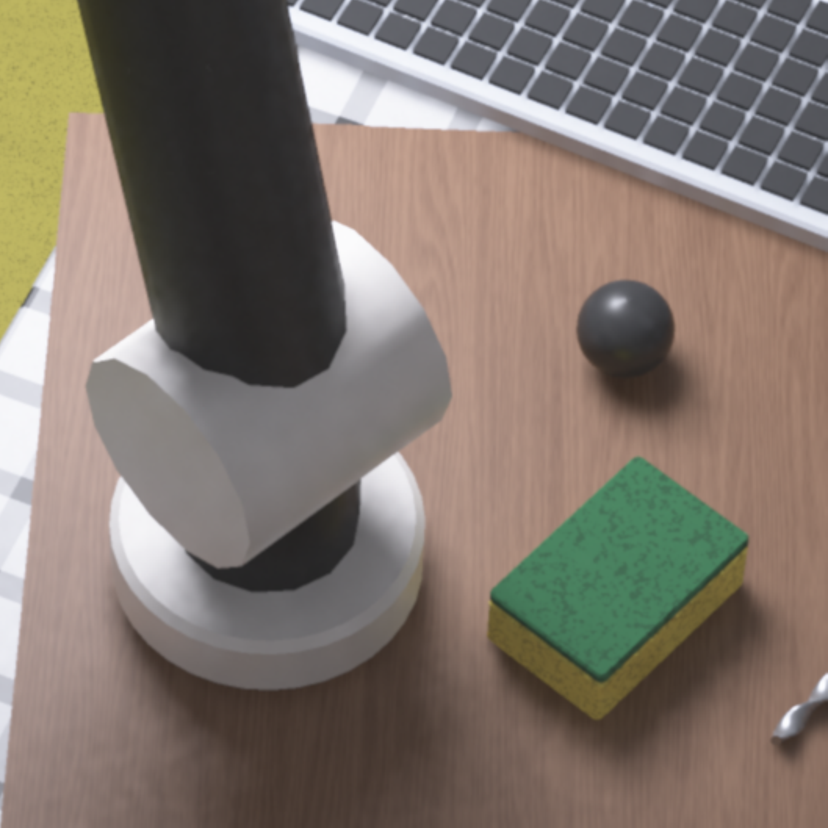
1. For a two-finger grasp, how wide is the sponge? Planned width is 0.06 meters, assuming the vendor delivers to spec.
Something like 0.07 meters.
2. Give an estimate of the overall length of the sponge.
Probably 0.1 meters.
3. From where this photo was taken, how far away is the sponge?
The sponge sits about 2.12 meters away.
